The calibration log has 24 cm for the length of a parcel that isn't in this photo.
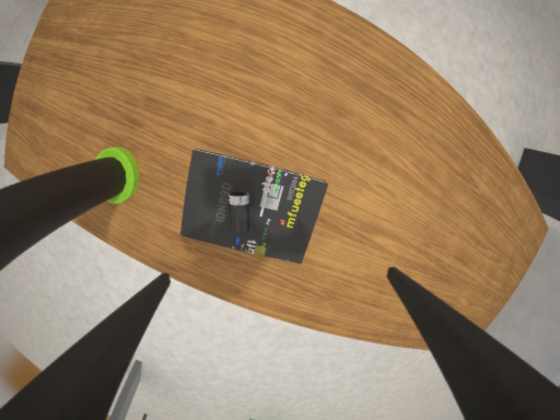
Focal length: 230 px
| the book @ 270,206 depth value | 32 cm. |
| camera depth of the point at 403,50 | 27 cm. |
